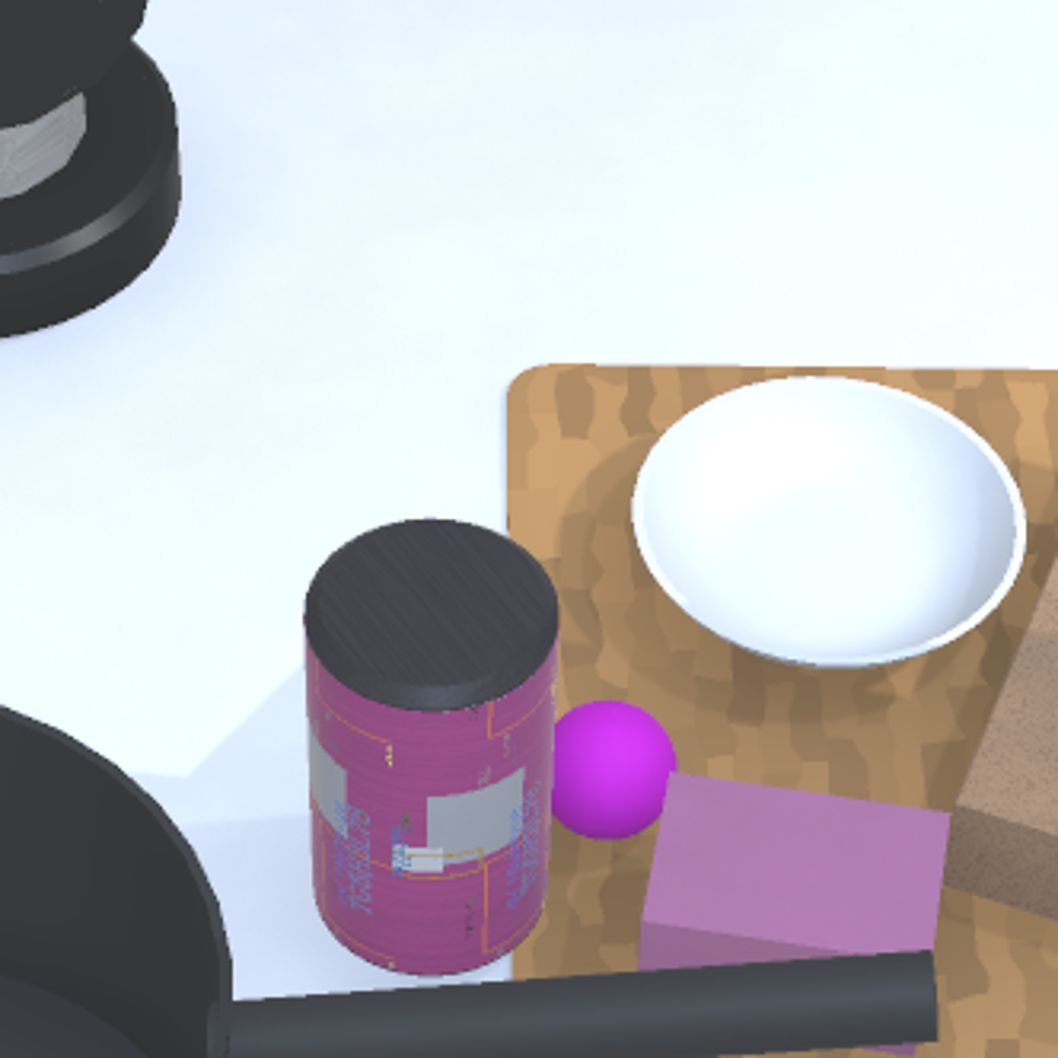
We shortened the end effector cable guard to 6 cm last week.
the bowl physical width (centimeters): 11.7
